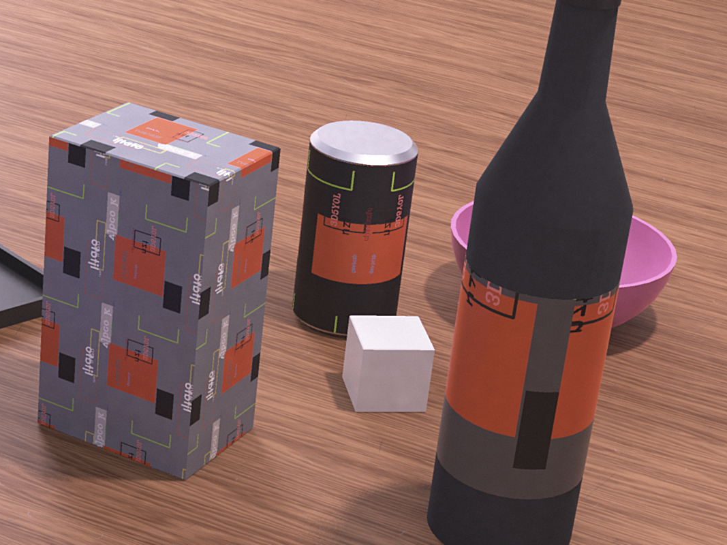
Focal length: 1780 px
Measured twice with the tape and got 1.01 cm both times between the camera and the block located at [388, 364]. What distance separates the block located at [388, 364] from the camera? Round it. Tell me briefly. I think there's been a mix-up: it looks like 1.01m, not 1.01 cm.
